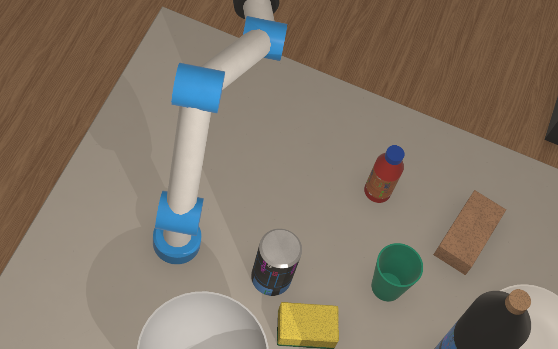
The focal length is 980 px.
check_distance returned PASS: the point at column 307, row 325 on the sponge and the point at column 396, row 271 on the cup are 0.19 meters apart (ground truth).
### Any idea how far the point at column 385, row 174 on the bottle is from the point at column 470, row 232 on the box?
0.18 meters

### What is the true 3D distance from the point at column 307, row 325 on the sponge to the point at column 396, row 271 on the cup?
0.19 meters

